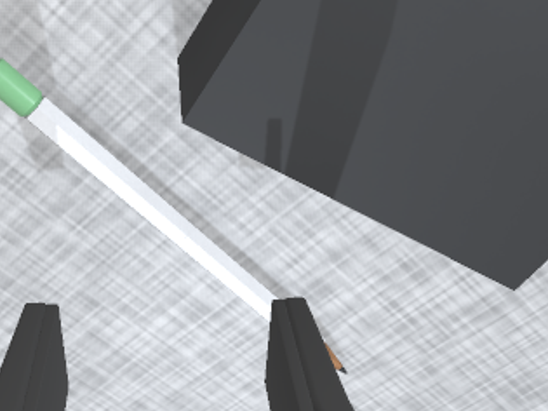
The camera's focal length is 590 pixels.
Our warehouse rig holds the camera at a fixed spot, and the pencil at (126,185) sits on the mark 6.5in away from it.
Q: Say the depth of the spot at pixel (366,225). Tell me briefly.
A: It's 7.8in away.
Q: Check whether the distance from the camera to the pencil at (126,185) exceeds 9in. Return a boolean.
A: False
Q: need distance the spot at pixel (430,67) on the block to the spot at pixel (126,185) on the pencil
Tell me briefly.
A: 3.4in
